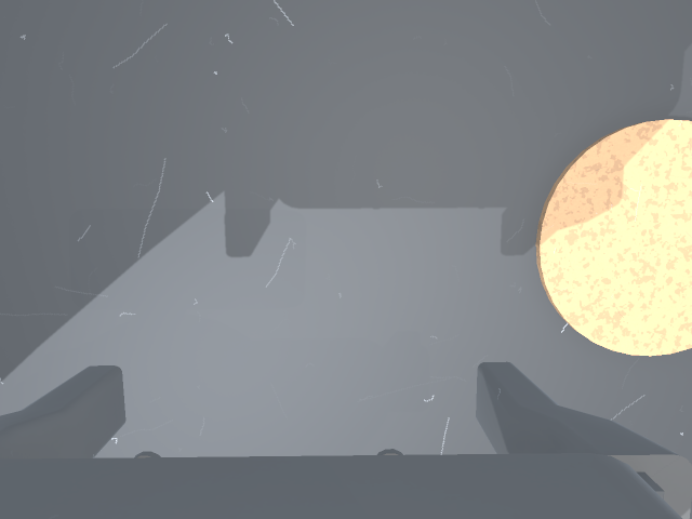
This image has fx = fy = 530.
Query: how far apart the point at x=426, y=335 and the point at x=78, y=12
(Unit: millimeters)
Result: 173 millimeters
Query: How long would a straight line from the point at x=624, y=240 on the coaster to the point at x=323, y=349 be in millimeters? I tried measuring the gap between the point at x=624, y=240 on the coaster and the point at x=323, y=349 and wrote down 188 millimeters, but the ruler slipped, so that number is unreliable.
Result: 120 millimeters
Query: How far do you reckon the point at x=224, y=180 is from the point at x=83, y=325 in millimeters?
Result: 79 millimeters
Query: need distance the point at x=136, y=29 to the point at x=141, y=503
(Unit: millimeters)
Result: 175 millimeters
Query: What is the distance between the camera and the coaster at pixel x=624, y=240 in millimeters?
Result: 196 millimeters
